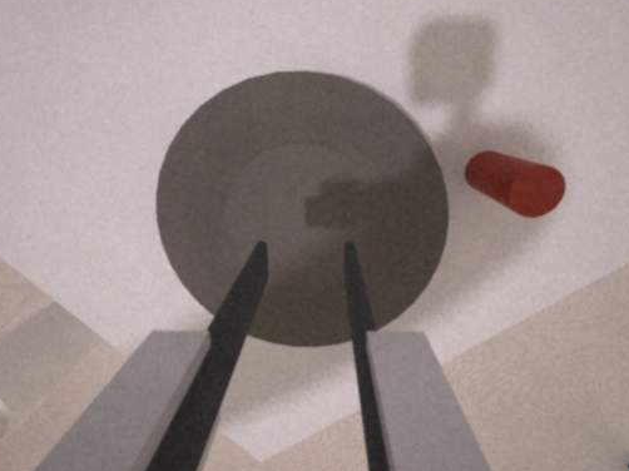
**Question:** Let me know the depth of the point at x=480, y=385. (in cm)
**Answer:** Roughly 124.1 centimeters.

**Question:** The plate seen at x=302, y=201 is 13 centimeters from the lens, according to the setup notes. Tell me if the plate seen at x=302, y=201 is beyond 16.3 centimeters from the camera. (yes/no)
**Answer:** no

